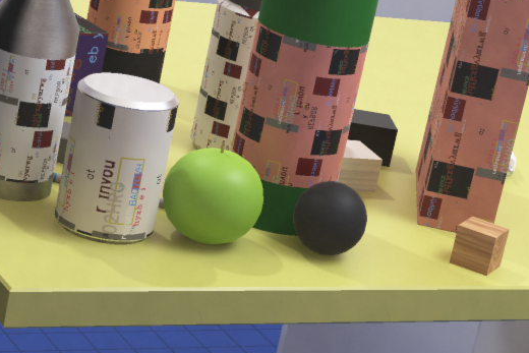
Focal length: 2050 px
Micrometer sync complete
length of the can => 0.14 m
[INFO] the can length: 0.14 m
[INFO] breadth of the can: 0.08 m
